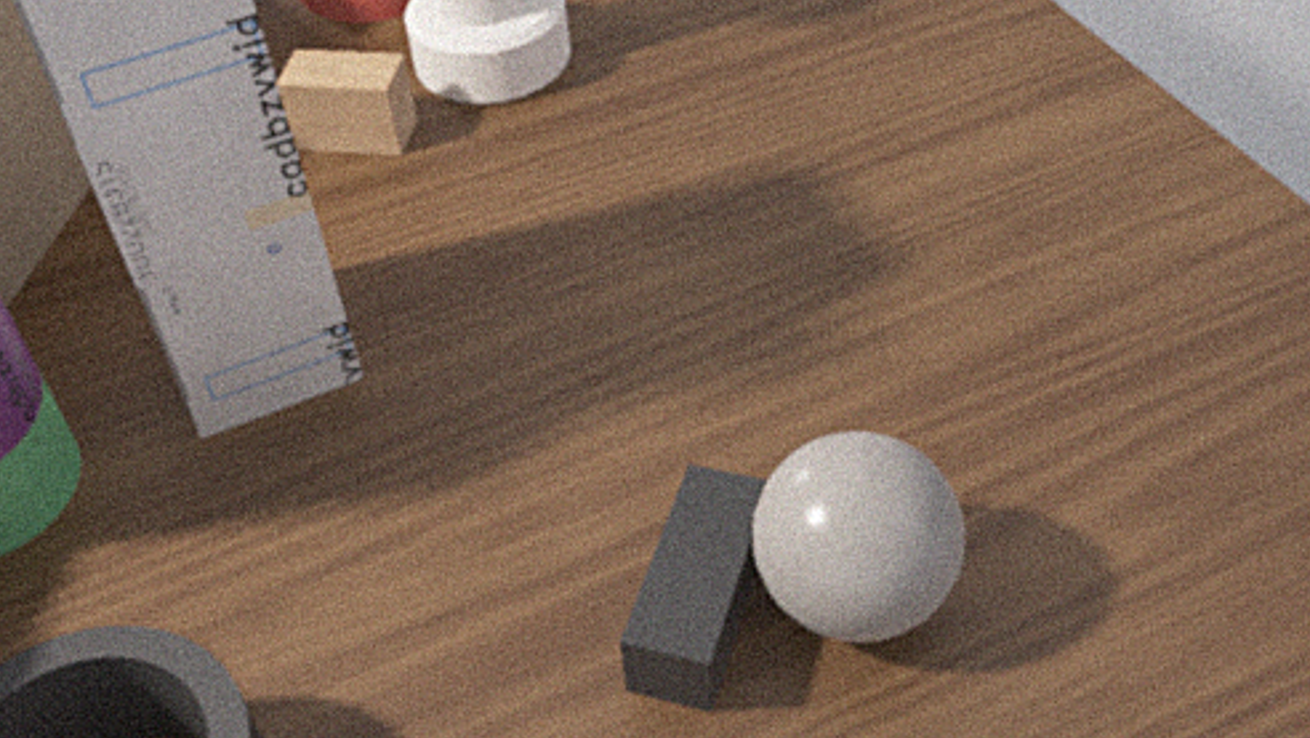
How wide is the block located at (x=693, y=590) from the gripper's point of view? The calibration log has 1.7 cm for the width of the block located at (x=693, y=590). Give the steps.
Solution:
Physical size = 1.7 cm (as stated)
So the width is 1.7 cm.
